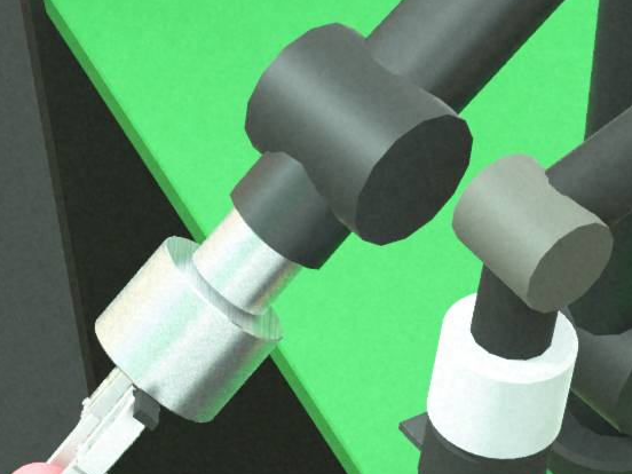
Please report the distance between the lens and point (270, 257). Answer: Approx. 3.22 m.
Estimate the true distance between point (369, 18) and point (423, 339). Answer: Approx. 0.27 m.
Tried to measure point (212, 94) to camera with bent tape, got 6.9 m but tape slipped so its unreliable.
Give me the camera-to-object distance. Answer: Approx. 3.89 m.
